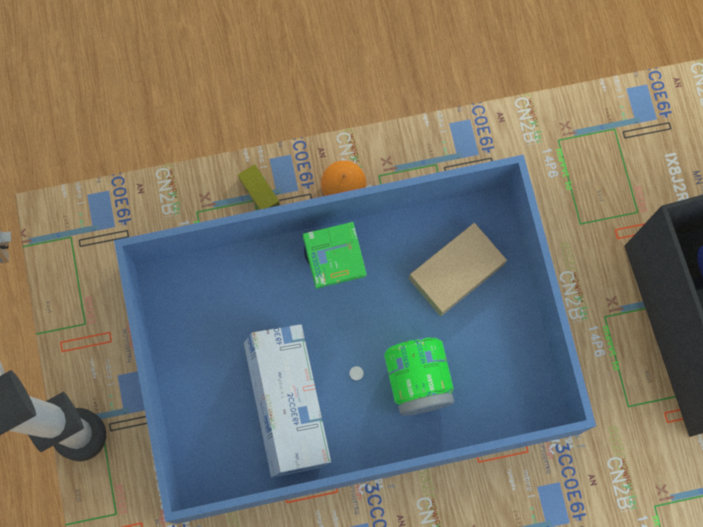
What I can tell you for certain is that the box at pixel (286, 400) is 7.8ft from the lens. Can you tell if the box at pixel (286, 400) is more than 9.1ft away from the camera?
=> no
